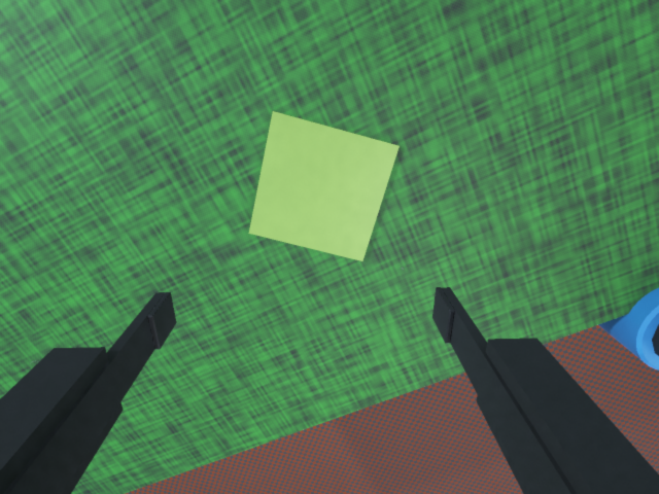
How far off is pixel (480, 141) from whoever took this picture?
Roughly 30.6 cm.

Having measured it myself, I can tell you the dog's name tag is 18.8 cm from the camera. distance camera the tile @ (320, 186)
Roughly 31.7 cm.

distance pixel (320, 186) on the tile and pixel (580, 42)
Roughly 22.6 cm.

